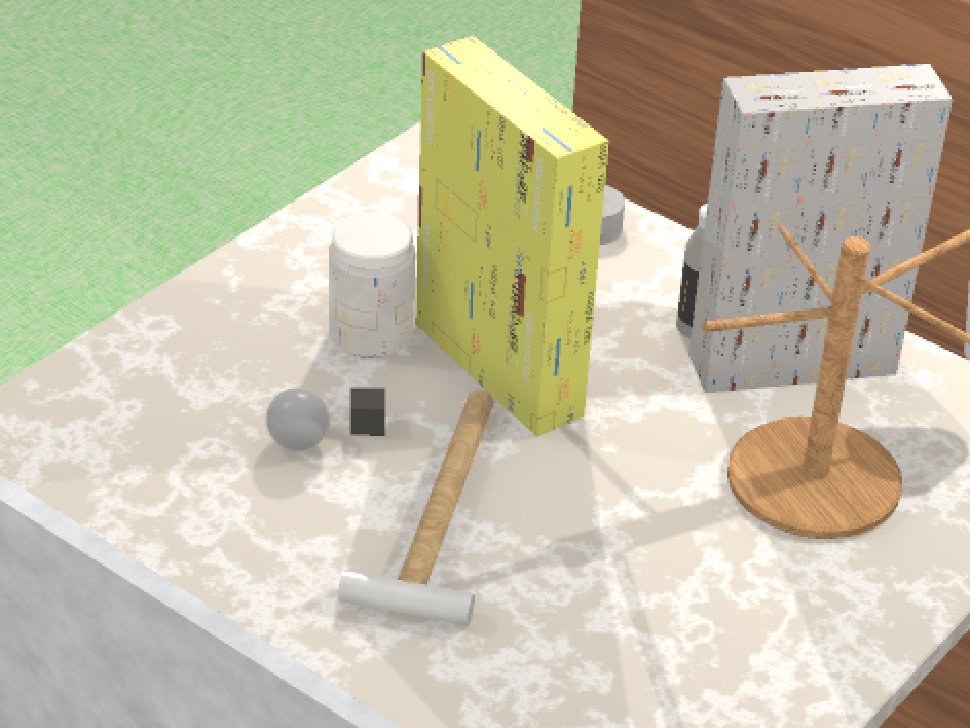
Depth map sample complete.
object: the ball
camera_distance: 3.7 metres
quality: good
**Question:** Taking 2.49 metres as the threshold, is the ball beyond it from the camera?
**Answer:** yep

